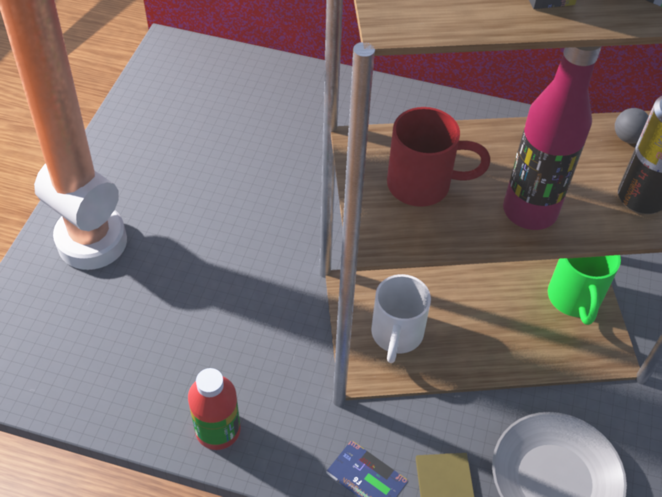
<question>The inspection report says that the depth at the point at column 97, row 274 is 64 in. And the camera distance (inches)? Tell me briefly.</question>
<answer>That's 64 in.</answer>
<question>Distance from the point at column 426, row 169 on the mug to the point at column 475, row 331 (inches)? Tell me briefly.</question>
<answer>Straight line: 19 in.</answer>
